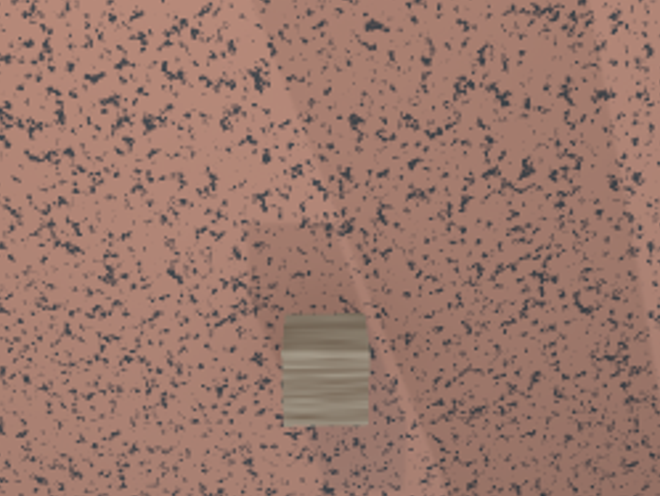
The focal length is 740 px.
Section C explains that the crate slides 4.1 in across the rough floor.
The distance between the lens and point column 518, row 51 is 8.5 in.
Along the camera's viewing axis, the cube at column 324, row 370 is 8.7 in out.
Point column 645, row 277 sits 9.4 in from the camera.
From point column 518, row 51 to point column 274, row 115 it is 2.9 in.
